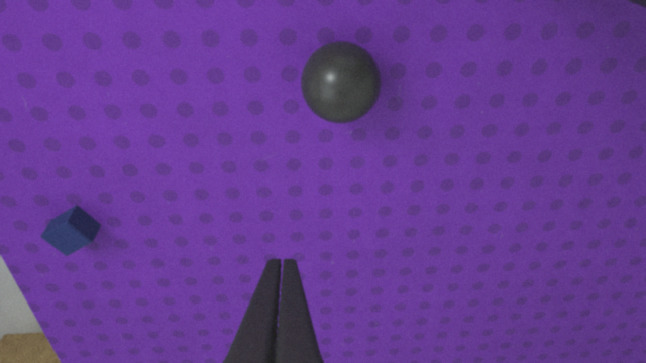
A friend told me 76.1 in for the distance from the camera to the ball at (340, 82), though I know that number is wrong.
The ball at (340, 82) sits 8.3 in from the camera.
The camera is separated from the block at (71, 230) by 10.9 in.
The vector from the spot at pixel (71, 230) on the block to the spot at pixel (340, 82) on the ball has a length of 7.4 in.
